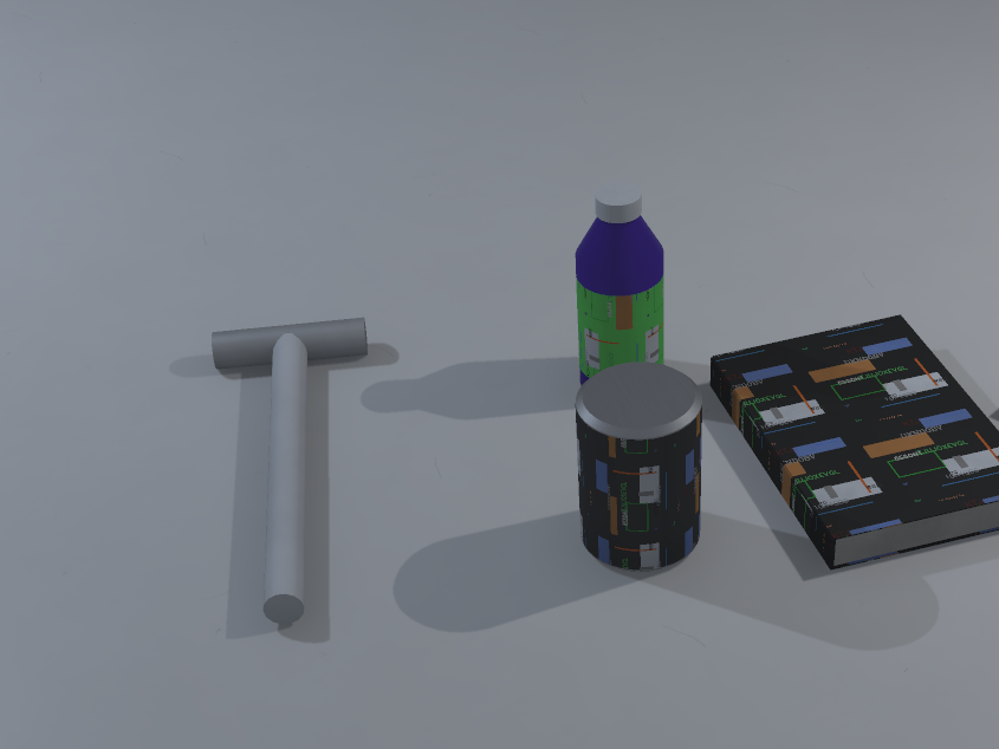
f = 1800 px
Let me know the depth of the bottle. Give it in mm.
1173
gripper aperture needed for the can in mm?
71
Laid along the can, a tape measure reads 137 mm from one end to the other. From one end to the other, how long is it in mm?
137
